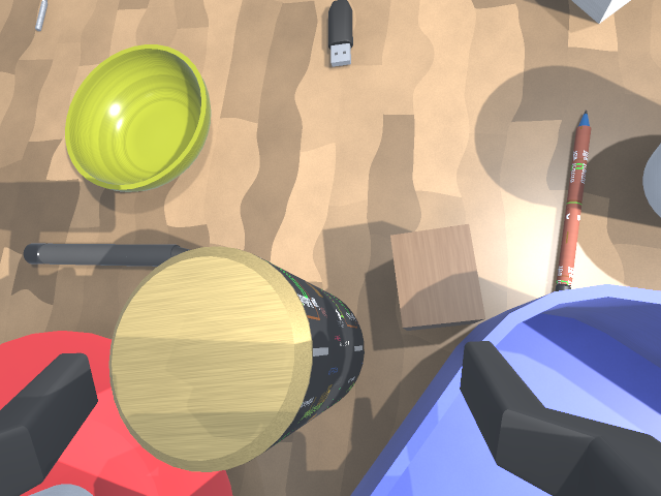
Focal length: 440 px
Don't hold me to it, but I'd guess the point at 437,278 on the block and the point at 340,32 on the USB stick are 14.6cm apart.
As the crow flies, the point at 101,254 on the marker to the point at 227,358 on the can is 18.3cm.
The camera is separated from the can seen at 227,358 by 12.7cm.
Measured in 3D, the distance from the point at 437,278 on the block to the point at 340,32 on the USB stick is 17.3cm.
